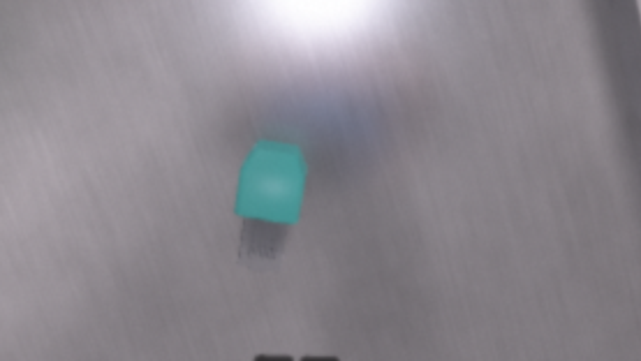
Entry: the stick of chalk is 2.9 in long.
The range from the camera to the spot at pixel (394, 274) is 9.4 in.
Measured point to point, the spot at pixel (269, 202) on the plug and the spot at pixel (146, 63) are 1.9 in apart.
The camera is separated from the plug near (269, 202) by 8.6 in.
